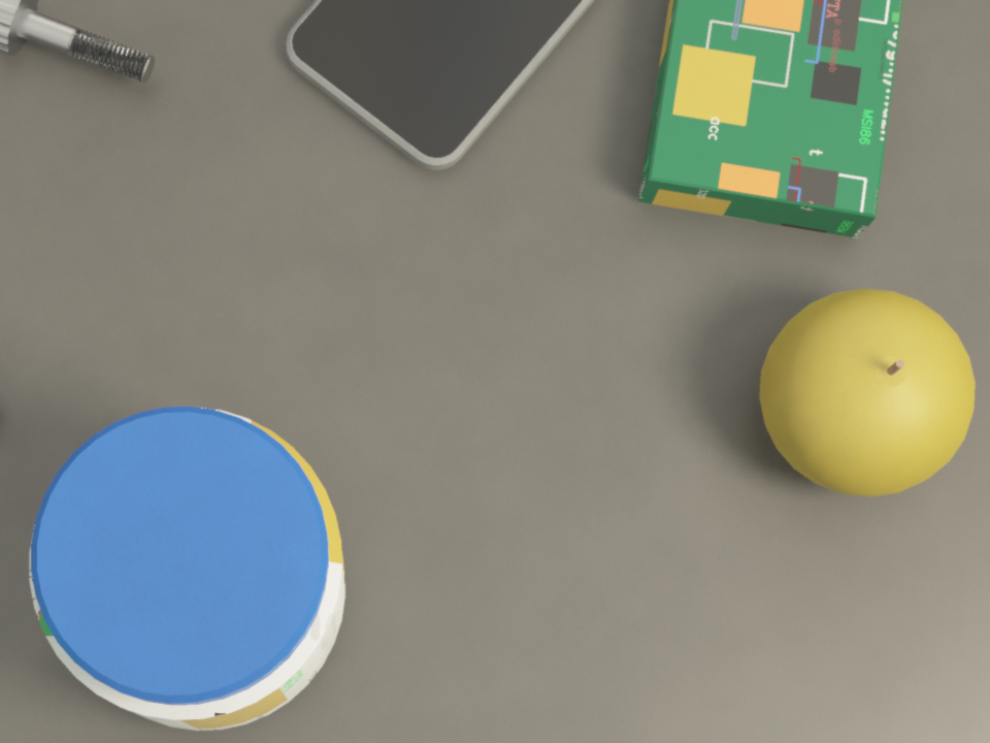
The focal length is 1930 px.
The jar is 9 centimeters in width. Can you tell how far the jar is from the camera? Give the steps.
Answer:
Actual size ≈ 9.0 cm, as given
Edges: (38, 515), (342, 616)
Size in pixels = √((342 - 38)² + (616 - 515)²) = 320 px
Depth = focal length · actual size / size in pixels = 1930 · 9.0 / 320 = 54.3 cm
